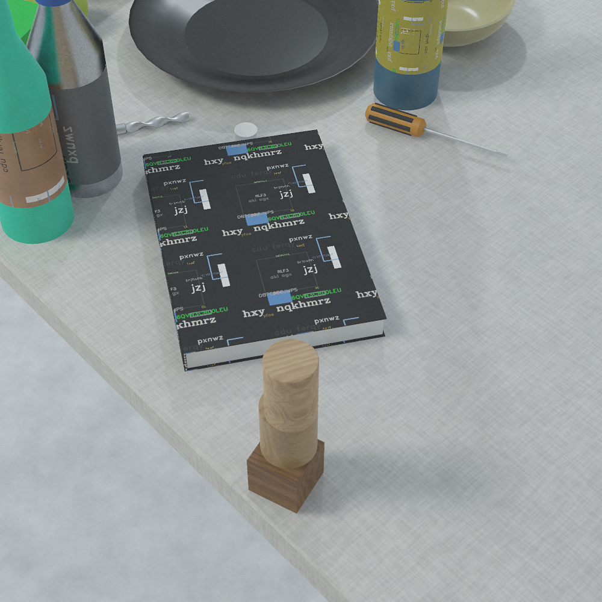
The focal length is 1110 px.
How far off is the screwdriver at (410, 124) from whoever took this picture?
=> Depth: 982 millimeters.
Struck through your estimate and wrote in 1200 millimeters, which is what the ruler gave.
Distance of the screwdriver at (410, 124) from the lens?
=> The camera is 1200 millimeters from the screwdriver at (410, 124).
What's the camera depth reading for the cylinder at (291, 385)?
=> Depth: 791 millimeters.
